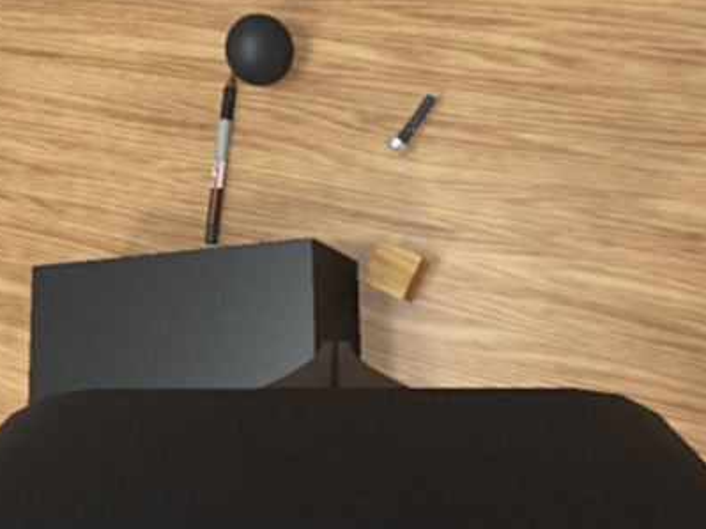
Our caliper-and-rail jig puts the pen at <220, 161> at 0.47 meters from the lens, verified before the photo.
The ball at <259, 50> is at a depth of 0.43 meters.
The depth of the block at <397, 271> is 0.4 meters.
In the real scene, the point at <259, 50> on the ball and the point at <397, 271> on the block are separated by 0.17 meters, point to point.
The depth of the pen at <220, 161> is 0.47 meters.
